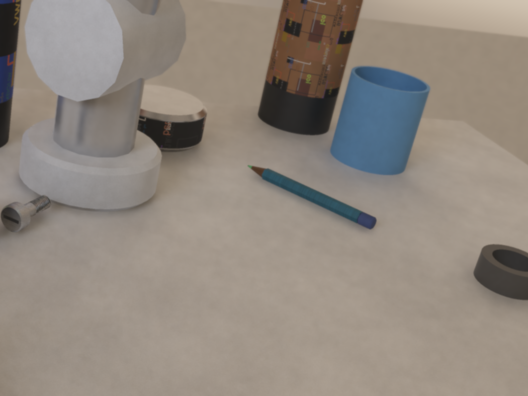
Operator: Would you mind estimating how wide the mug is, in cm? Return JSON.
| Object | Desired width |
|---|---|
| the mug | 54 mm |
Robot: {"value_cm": 7.2}
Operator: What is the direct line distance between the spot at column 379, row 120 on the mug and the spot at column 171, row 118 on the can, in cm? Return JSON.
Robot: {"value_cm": 19.1}
